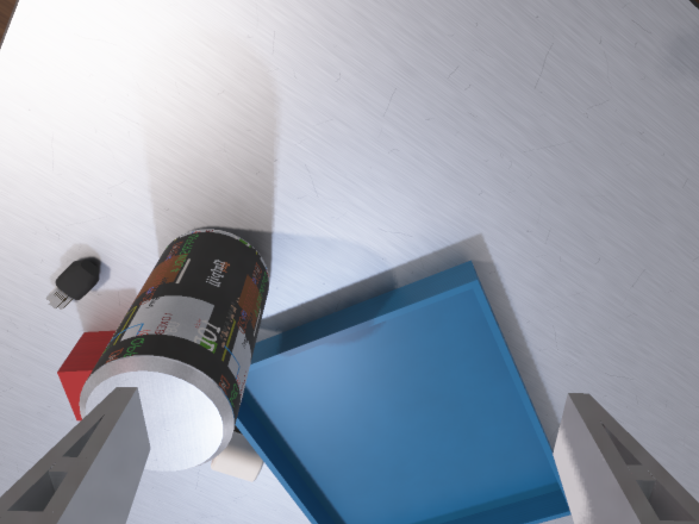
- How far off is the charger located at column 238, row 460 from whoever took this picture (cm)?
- Somewhere near 40 cm.
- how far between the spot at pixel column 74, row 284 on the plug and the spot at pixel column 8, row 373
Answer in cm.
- 11 cm
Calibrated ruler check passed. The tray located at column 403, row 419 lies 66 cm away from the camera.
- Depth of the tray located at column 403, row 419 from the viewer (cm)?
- That's 66 cm.
